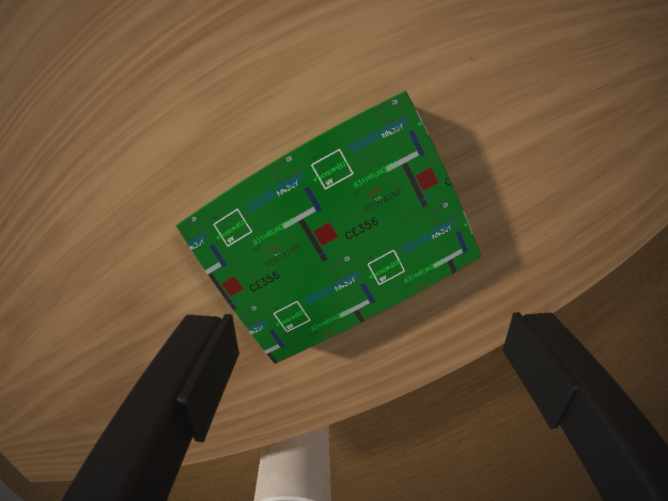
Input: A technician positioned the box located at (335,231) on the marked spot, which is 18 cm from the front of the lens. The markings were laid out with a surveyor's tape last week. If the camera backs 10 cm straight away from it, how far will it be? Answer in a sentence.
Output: That comes to 28 cm.
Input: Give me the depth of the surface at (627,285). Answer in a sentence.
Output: Relative to the camera, the surface at (627,285) sits at a depth of 107.6 cm.
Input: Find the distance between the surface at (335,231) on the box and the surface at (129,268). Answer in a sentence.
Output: The segment joining the surface at (335,231) on the box and the surface at (129,268) has a length of 16.1 cm.
